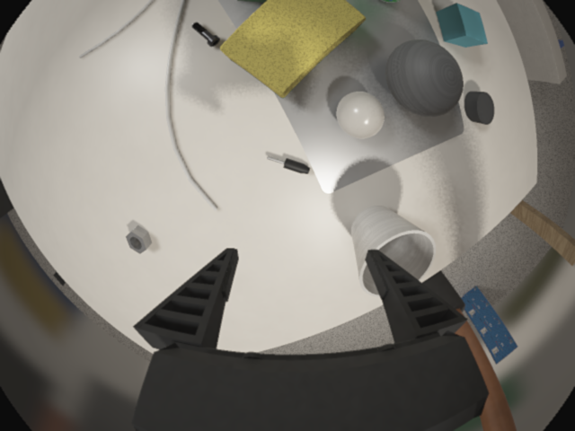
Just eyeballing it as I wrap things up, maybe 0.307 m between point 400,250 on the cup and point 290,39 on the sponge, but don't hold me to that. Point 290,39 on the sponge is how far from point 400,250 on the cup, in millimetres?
240
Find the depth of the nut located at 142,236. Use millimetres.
224
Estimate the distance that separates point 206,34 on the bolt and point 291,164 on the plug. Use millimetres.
155
